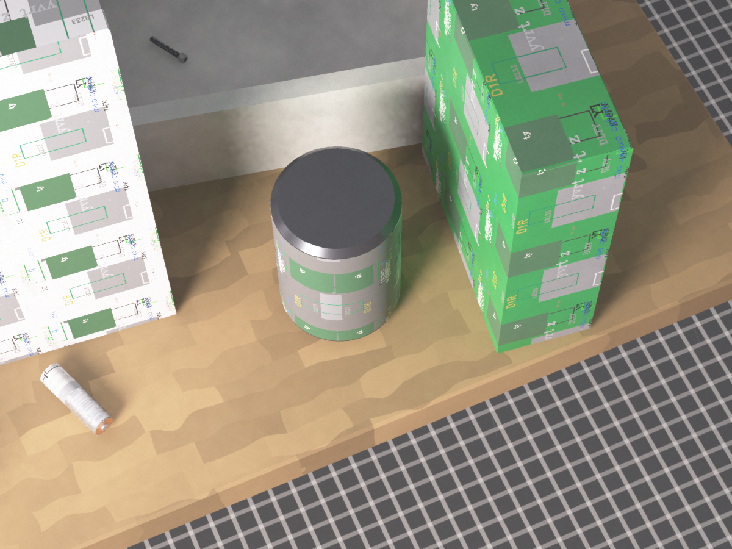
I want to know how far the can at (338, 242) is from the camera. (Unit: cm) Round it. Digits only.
92
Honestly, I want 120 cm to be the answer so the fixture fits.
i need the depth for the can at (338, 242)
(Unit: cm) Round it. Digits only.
92
